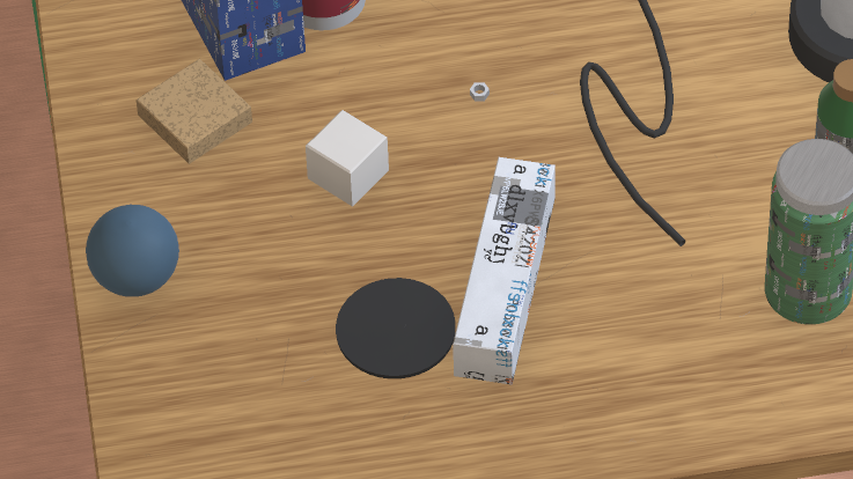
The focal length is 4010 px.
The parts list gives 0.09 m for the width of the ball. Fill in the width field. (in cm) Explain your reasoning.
Physical size = 9.0 cm (your figure)
No estimate is needed, so the answer is 9.0 cm.
